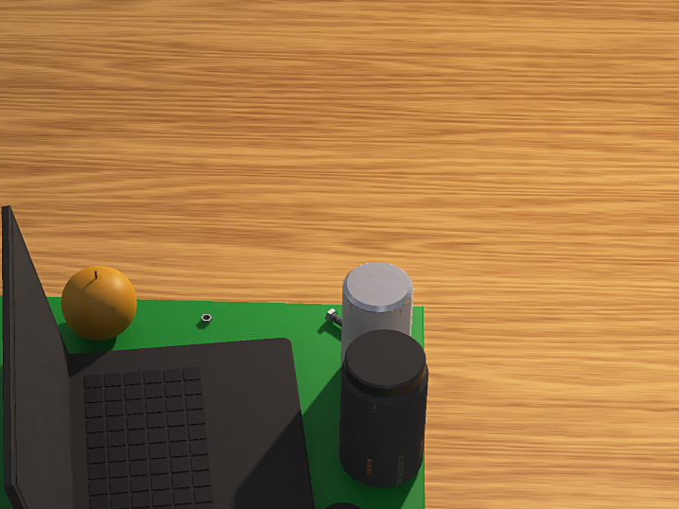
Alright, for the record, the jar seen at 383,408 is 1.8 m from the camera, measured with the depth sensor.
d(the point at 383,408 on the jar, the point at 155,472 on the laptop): 0.23 m
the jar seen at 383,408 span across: 0.08 m
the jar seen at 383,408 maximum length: 0.15 m
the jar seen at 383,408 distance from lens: 1.8 m
